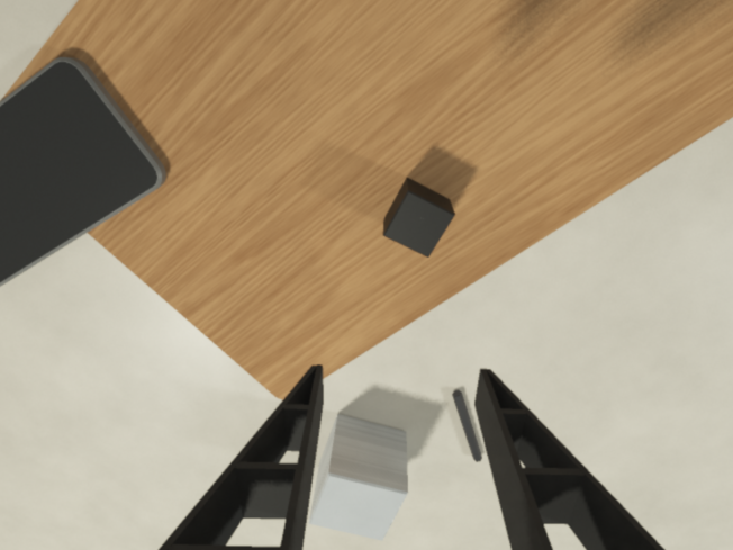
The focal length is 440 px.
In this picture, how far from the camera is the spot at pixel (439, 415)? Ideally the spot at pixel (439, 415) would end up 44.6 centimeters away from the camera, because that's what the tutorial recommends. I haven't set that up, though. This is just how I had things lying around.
33.5 centimeters
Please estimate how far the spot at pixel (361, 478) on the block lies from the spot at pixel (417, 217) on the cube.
17.8 centimeters
